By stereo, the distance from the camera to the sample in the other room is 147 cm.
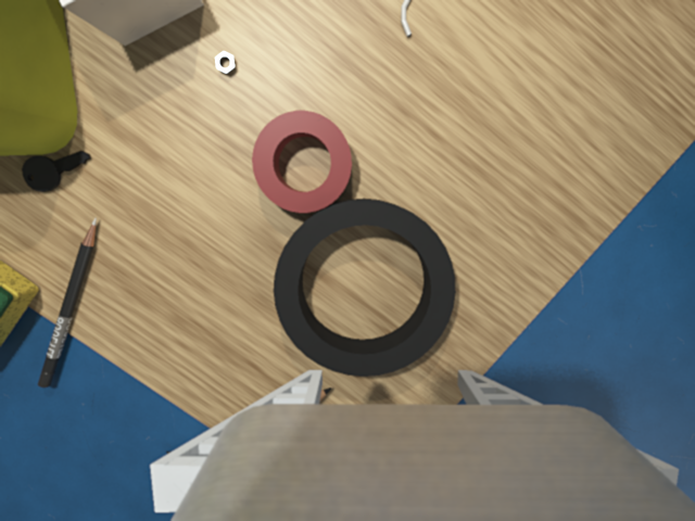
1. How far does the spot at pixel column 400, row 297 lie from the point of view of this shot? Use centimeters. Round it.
Close to 25 cm.
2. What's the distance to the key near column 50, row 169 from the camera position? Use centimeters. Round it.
24 cm from the camera.
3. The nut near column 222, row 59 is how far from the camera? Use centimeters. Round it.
Depth: 23 cm.
